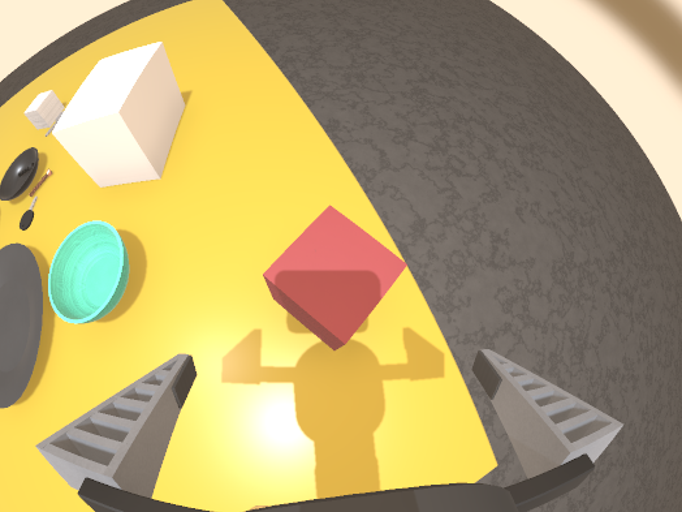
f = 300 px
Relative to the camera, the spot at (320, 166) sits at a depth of 27.2 cm.
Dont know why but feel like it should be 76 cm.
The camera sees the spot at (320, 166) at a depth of 27.2 cm.
